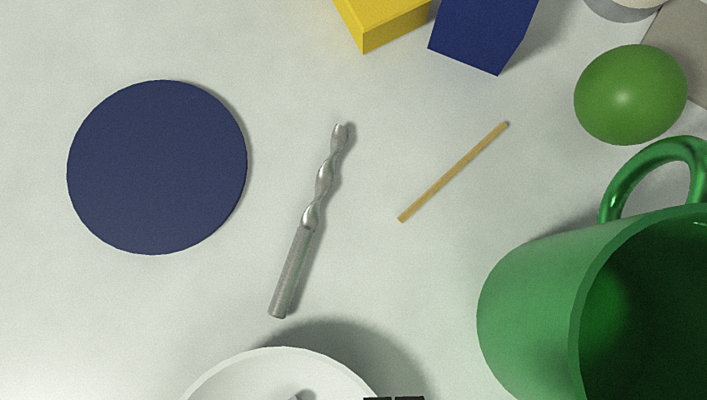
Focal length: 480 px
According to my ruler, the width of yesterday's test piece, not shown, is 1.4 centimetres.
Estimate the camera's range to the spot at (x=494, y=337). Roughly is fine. 21 centimetres, roughly.
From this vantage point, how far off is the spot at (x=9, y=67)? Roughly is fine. 27 centimetres or so.
